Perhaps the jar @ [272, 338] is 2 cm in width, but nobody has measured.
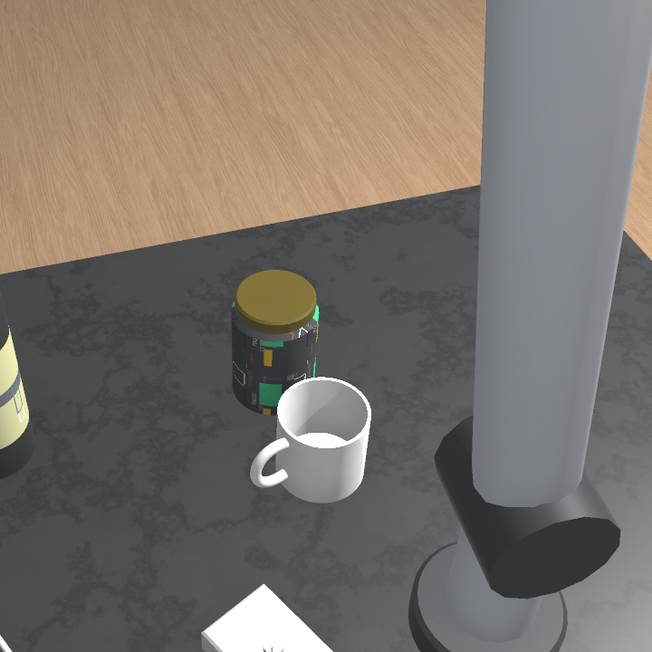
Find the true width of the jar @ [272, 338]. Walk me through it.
Distance ~ 92.3 cm
Opposite edges: (232, 342), (316, 342)
Span in the image = 316 - 232 = 84 px
Focal length ~ 1000 px
Physical span = distance * span in the image / focal length = 92.3 * 84 / 1000 = 7.8 cm
